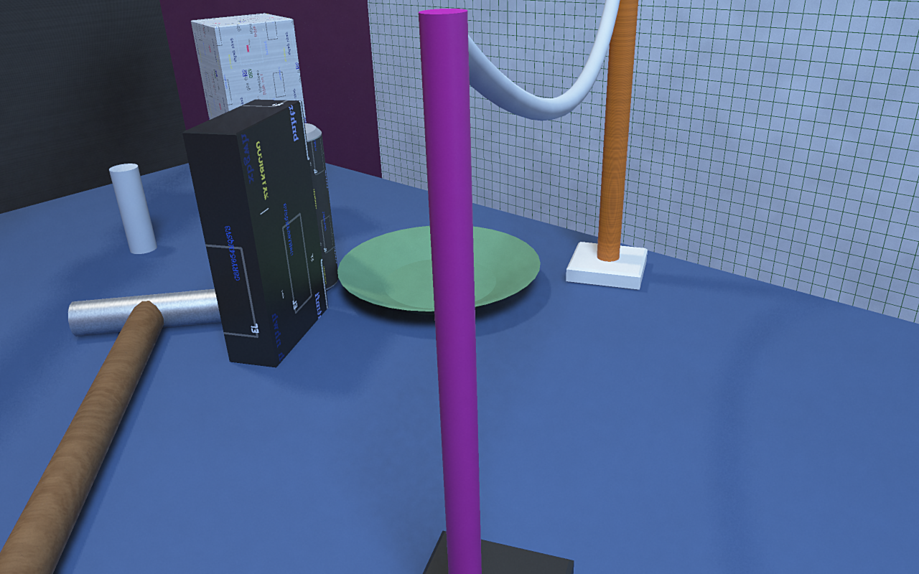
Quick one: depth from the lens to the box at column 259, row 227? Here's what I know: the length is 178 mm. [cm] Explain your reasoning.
Physical size = 17.8 cm (as stated)
Opposite edges: (240, 106), (274, 367)
Size in the image = sqrt((274 - 240)**2 + (367 - 106)**2) = 263 px
Focal length ~ 730 px
Depth = focal length * physical size / size in the image = 730 * 17.8 / 263 = 49.4 cm
